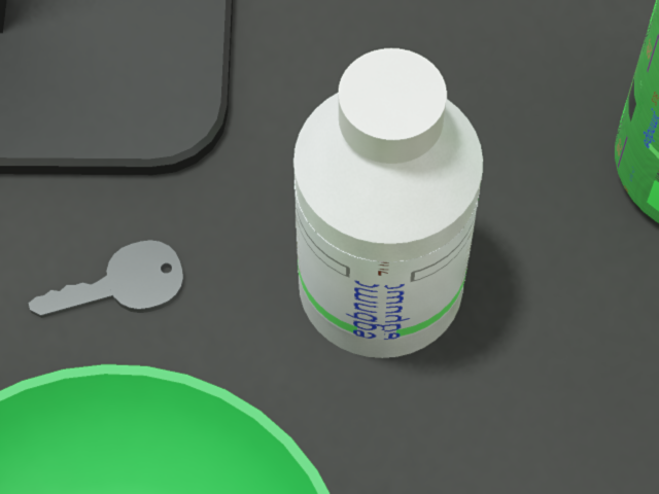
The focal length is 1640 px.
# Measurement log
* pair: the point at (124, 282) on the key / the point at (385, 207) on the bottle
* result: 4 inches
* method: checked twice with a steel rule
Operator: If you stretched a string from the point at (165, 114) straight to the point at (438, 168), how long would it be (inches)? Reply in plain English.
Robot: Straight line: 4.6 inches.
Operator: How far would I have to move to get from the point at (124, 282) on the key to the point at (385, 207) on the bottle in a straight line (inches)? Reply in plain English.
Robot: It comes to 4 inches.
